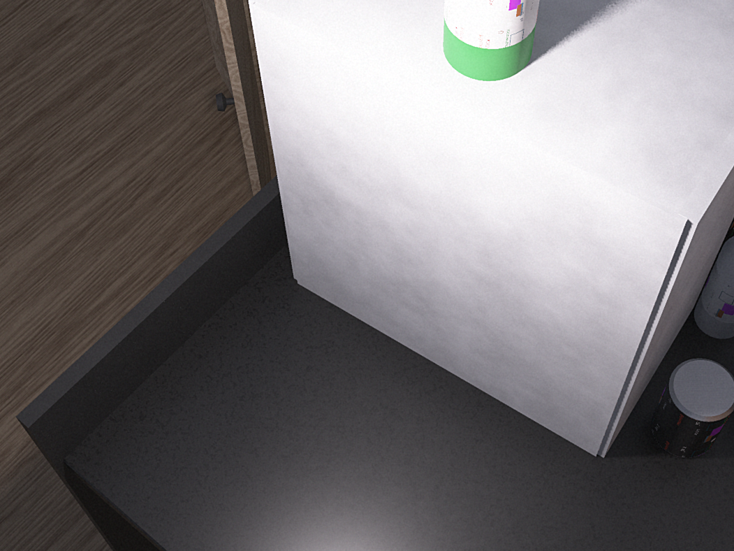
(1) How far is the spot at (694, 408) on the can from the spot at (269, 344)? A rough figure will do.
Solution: 50 centimeters
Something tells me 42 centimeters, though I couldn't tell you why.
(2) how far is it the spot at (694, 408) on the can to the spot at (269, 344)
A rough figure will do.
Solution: 50 centimeters
